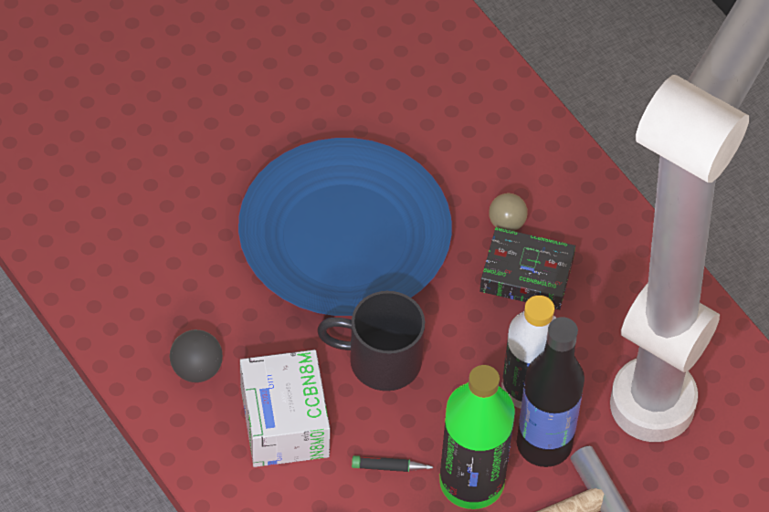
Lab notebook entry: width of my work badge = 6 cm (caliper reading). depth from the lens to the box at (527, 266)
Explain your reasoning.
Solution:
Real size ≈ 9.1 cm
Edge pixels: (487, 259), (568, 277)
Size in pixels = √((568 − 487)² + (277 − 259)²) = 83 px
Focal length ≈ 2790 px
Distance = focal length × real size ÷ size in pixels = 2790 × 9.1 ÷ 83 = 305.9 cm
